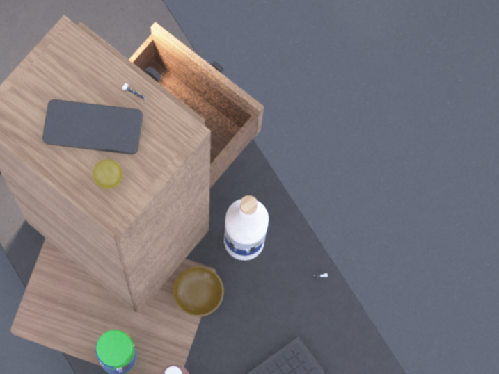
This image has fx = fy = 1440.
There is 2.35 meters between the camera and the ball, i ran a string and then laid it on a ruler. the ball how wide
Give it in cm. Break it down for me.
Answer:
Depth = 235.0 cm (as stated)
Endpoints: (92, 174), (122, 174)
Span in pixels = 122 - 92 = 30 px
Real span = depth * span in pixels / focal length = 235.0 * 30 / 1440 = 4.9 cm
